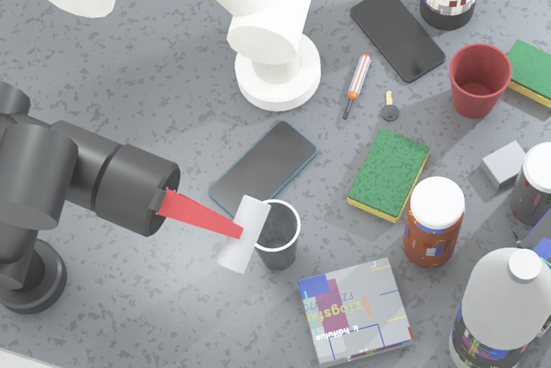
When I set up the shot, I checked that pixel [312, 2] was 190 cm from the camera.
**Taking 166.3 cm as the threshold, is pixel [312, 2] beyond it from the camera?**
Yes.

